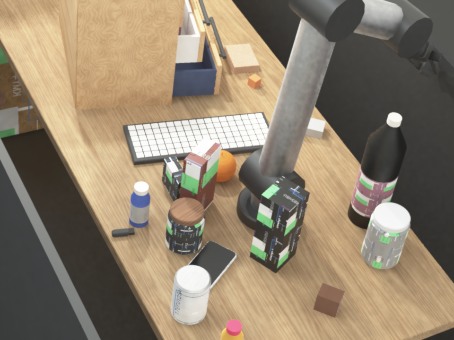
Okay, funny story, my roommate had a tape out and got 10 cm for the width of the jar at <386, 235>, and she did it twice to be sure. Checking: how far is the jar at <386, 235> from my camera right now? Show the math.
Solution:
True size ≈ 10.0 cm (given)
Opposite edges: (367, 229), (404, 241)
Apparent size = √((404 - 367)² + (241 - 229)²) = 39 px
Focal length ≈ 1060 px
Depth = focal length · true size / apparent size = 1060 · 10.0 / 39 = 271.8 cm
